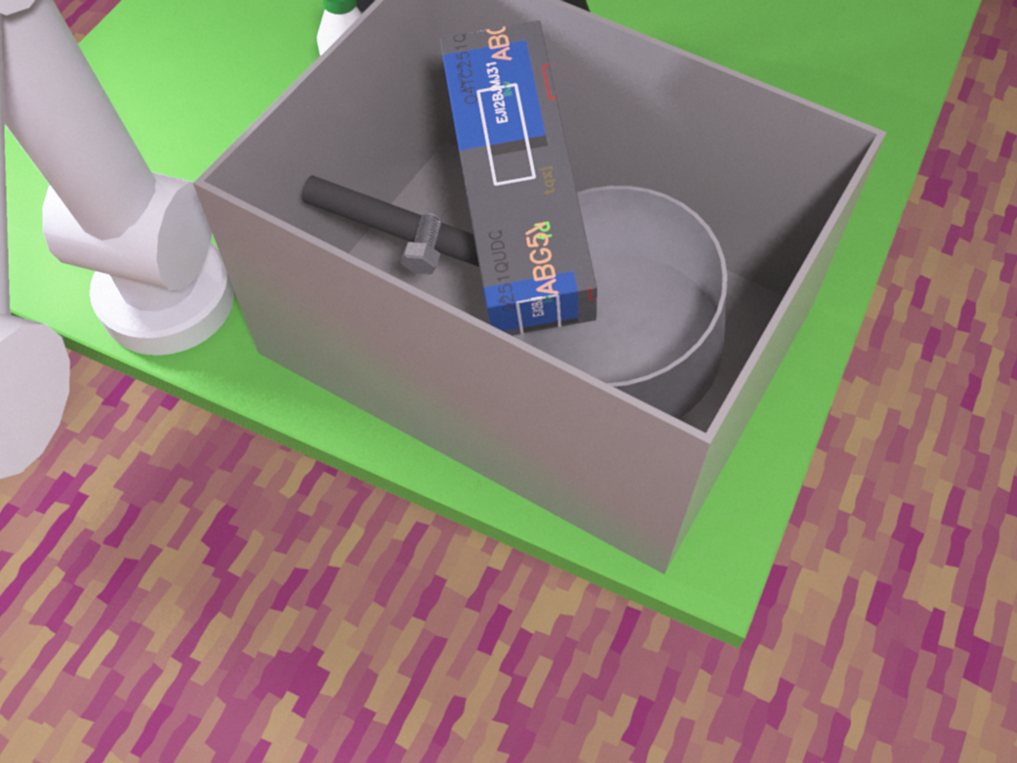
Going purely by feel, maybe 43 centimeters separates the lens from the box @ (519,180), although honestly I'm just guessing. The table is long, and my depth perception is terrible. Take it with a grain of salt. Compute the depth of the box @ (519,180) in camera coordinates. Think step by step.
Real size ≈ 22.6 cm
Edge pixels: (493, 28), (547, 328)
Apparent size = √((547 − 493)² + (328 − 28)²) = 305 px
Focal length ≈ 1050 px
Distance from the camera = focal length × real size ÷ apparent size = 1050 × 22.6 ÷ 305 = 77.8 cm
